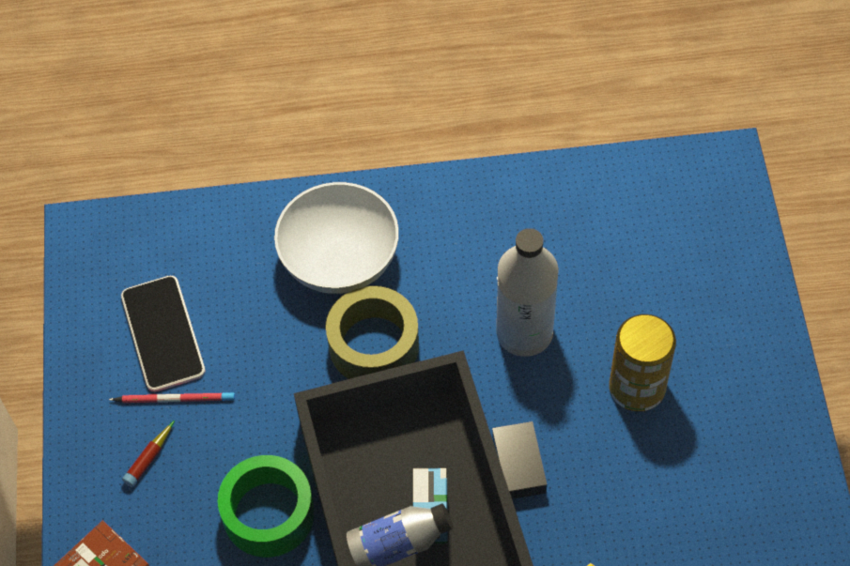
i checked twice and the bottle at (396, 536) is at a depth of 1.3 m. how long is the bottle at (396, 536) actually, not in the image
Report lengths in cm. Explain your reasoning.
Depth ≈ 130.0 cm, as given
Edges: (352, 554), (449, 515)
Size in the image = sqrt((449 - 352)^2 + (554 - 515)^2) = 105 px
Focal length ≈ 1650 px
Actual size = depth * size in the image / focal length = 130.0 * 105 / 1650 = 8.3 cm
